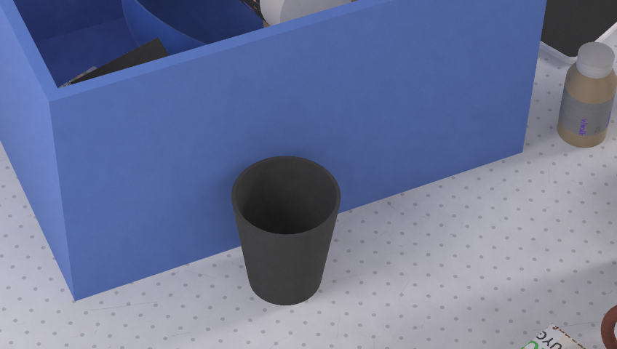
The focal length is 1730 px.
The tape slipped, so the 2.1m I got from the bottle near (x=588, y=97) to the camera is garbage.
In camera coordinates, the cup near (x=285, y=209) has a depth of 1.36m.
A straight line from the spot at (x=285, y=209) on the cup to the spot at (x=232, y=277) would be 0.07m long.
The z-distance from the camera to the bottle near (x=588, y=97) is 1.42m.
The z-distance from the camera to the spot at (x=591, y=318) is 1.34m.
